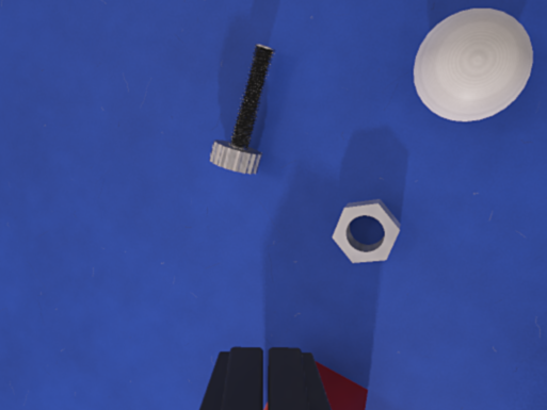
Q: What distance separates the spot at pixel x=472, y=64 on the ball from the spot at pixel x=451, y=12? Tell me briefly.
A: About 1.9 inches apart.
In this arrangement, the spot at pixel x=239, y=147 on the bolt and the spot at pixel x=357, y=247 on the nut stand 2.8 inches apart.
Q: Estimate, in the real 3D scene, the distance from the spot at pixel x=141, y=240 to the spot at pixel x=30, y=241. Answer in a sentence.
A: It comes to 3.2 inches.
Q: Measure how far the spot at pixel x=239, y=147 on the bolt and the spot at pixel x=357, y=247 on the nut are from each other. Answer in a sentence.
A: It comes to 2.8 inches.
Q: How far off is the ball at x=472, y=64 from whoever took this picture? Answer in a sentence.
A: The depth is 5.9 inches.
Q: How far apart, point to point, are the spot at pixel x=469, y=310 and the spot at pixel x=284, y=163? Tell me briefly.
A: Straight line: 4.3 inches.
